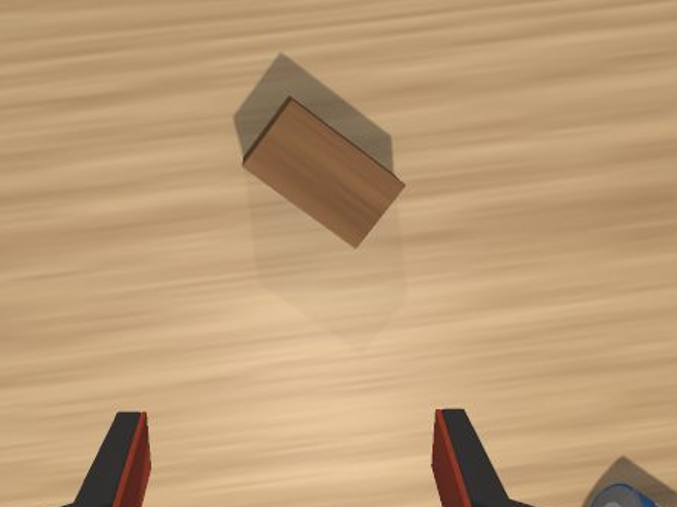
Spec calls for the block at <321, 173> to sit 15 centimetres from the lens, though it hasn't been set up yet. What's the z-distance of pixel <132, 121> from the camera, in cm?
about 25 centimetres
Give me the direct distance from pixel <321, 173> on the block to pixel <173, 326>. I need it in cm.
about 8 centimetres
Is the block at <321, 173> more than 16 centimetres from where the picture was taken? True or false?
true
